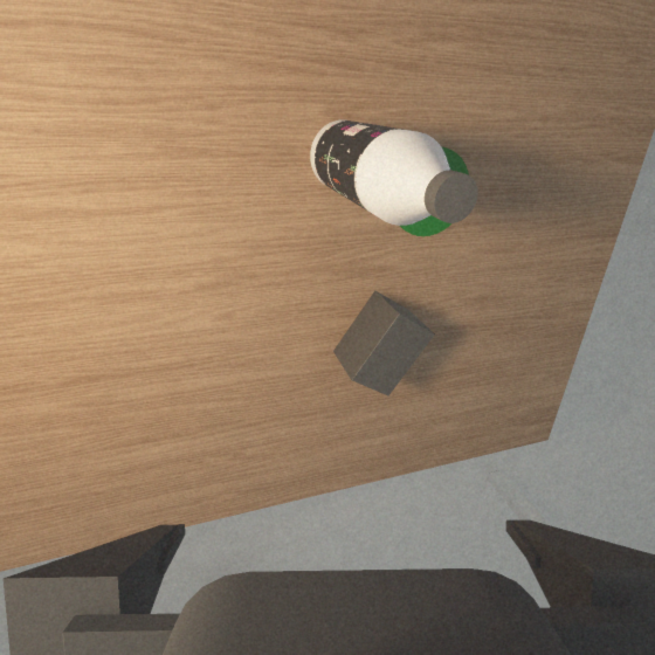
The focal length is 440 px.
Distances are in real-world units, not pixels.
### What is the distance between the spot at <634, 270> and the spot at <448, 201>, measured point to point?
1.75 m

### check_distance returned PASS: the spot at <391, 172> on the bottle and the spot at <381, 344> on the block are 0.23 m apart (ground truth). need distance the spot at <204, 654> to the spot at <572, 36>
0.606 m

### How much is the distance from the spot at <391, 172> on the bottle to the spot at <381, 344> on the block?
0.23 m

